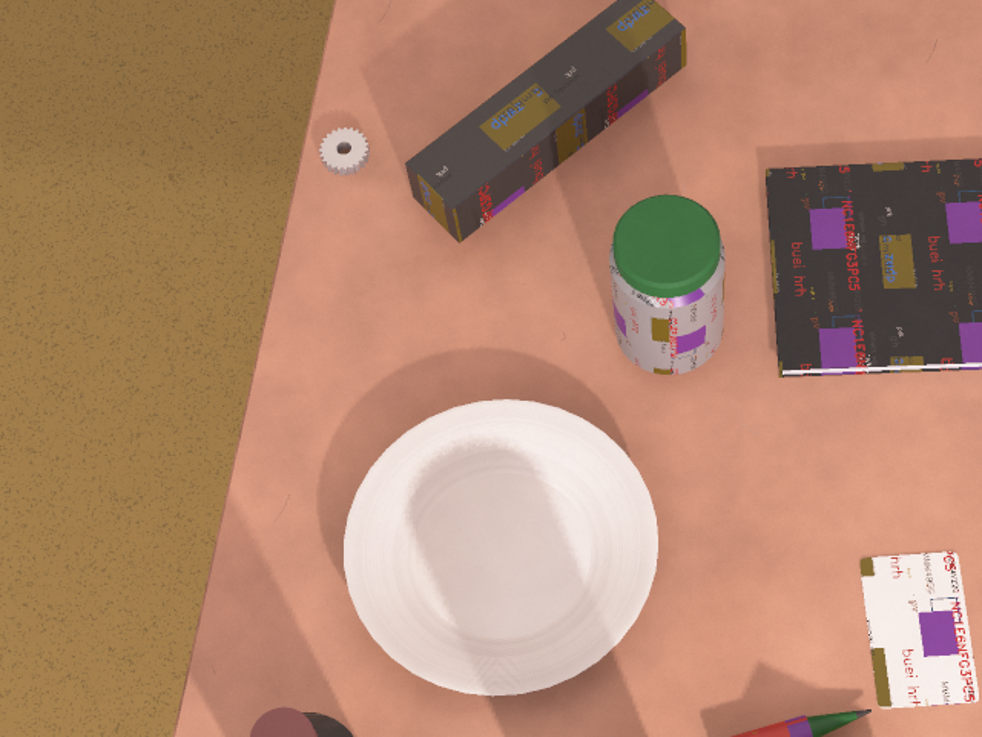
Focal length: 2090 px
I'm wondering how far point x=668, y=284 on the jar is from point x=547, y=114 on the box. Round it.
It comes to 18 centimeters.
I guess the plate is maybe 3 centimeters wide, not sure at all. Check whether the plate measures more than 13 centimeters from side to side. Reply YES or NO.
YES
